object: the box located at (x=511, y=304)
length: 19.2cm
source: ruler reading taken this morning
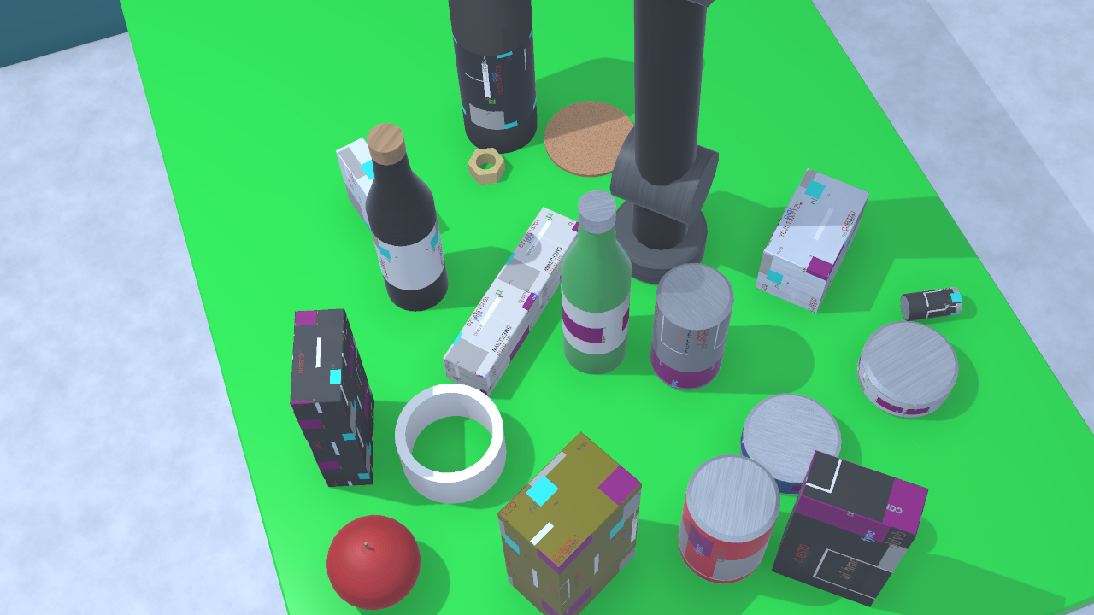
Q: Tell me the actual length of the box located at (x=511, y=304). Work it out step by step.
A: Real size = 19.2 cm (your figure)
No estimate is needed, so the answer is 19.2 cm.
